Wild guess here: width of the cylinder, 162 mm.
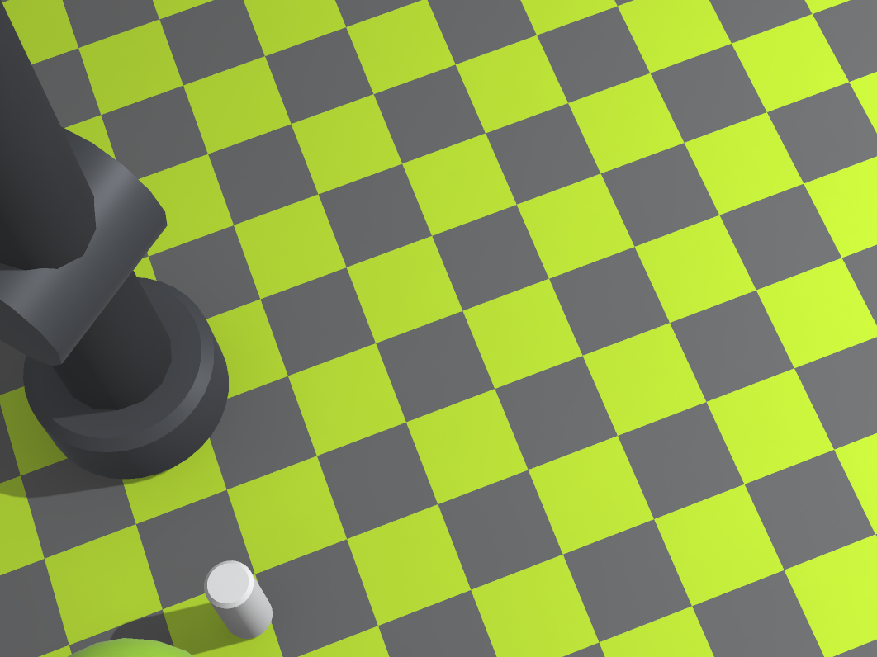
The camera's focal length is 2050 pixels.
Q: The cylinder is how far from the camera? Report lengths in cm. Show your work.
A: Physical size ≈ 1.7 cm
Edges: (218, 613), (258, 586)
Apparent size = √((258 - 218)² + (613 - 586)²) = 48 px
Depth = focal length · physical size / apparent size = 2050 · 1.7 / 48 = 72.6 cm
